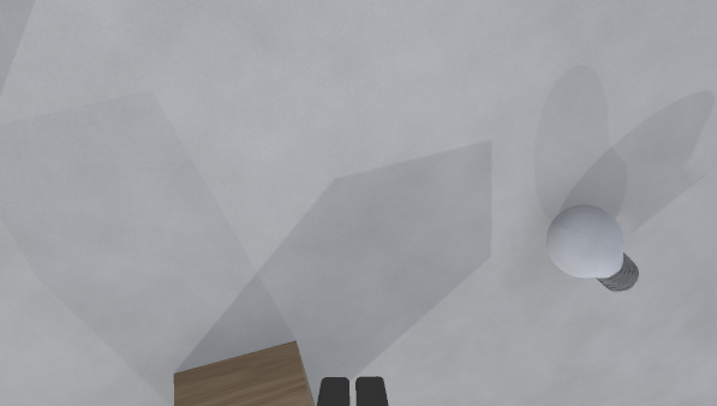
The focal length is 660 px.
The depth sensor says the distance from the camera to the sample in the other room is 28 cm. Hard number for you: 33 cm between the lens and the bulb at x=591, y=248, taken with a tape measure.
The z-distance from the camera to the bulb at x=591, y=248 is 33 cm.
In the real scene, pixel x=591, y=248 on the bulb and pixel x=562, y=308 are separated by 9 cm, point to point.
